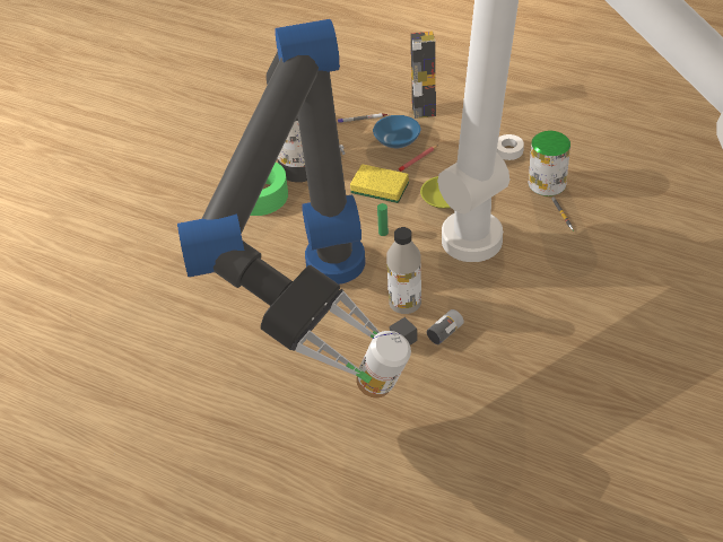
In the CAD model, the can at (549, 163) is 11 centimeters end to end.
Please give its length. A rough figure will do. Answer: 11 centimeters.
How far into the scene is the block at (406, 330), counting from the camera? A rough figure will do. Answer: The camera is 165 centimeters from the block at (406, 330).
